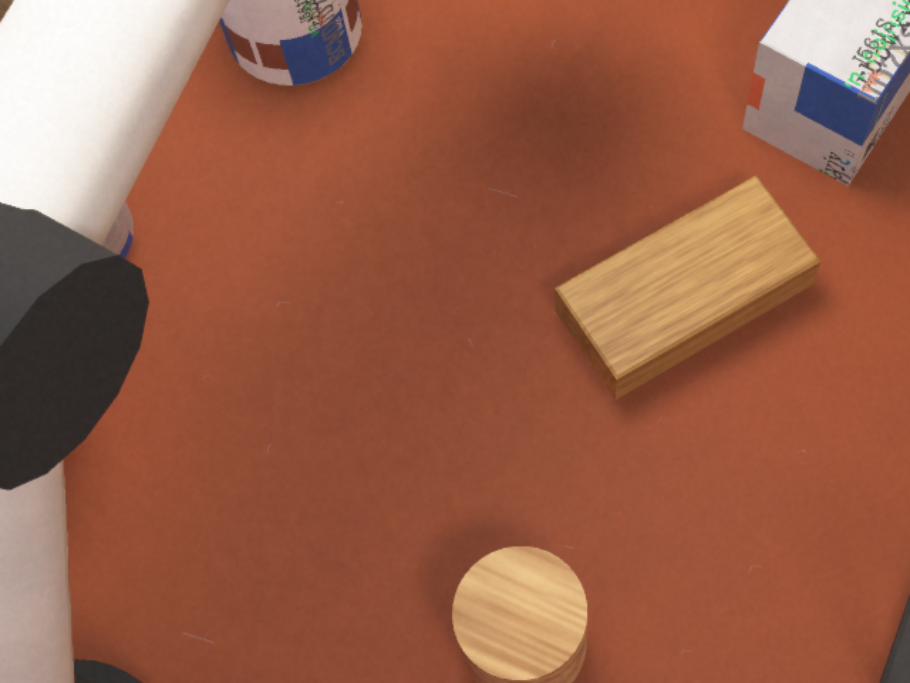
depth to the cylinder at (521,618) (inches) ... 25
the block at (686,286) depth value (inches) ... 29
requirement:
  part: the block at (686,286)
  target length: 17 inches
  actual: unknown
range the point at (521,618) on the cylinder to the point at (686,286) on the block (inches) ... 8
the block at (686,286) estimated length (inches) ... 5
